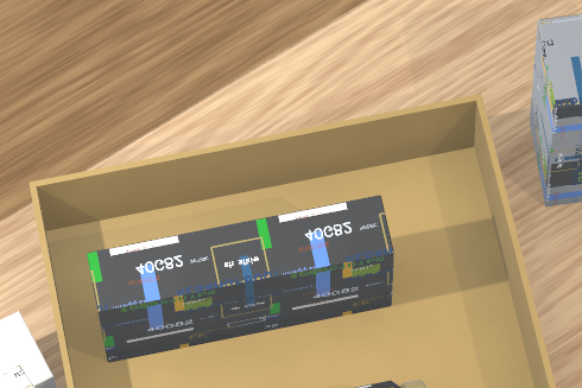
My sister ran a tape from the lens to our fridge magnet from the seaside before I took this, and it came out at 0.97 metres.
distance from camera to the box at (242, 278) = 2.2 metres
